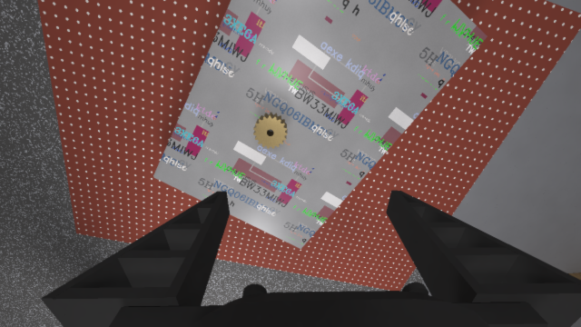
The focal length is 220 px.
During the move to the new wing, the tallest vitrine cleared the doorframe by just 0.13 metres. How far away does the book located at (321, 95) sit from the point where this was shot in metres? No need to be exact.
0.18 metres

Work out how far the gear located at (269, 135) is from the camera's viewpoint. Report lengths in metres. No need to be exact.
0.18 metres

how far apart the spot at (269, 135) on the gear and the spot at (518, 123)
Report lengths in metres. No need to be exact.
1.22 metres

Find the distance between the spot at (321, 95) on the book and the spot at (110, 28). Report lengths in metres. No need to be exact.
0.18 metres

